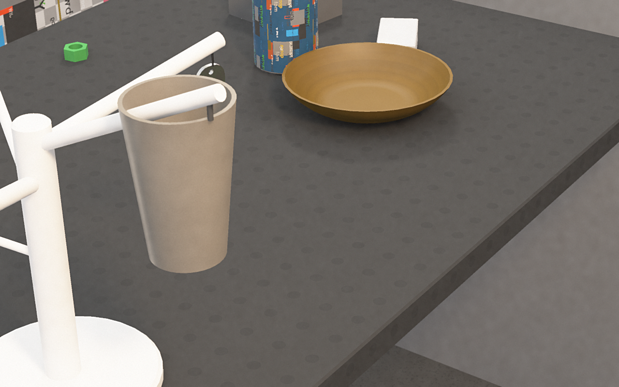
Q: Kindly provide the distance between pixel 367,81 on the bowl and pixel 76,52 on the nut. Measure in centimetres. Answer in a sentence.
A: It comes to 34.6 cm.
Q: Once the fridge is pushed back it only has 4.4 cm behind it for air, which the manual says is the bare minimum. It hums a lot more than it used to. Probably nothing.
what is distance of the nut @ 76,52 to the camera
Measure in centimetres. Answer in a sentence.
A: It's roughly 152.3 cm from the lens.
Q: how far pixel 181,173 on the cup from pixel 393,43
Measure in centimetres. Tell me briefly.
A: Roughly 71.5 cm in a straight line.
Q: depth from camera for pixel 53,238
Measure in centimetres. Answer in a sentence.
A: The depth is 91.1 cm.
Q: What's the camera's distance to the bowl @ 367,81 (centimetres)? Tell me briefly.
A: Estimated at 145.5 cm.
